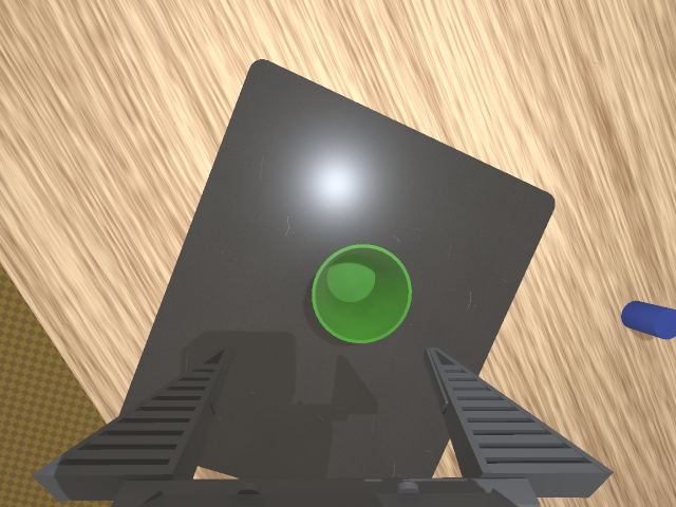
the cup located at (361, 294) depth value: 33.5 cm
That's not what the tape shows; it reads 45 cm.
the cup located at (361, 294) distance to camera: 45 cm
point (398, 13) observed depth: 42 cm
